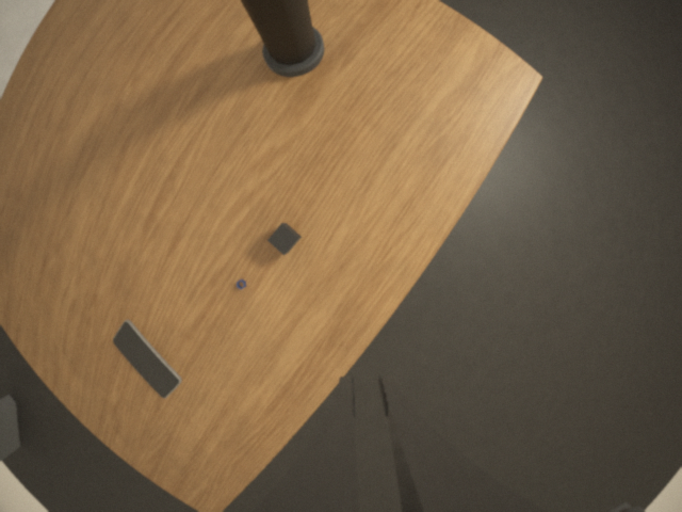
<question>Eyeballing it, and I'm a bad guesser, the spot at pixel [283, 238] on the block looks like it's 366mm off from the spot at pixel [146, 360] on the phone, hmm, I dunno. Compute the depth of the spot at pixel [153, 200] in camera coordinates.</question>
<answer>424mm</answer>
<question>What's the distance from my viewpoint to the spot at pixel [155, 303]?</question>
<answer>445mm</answer>
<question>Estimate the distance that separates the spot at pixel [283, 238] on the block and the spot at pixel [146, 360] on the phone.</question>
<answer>340mm</answer>
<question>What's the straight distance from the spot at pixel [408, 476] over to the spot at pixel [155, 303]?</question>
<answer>498mm</answer>
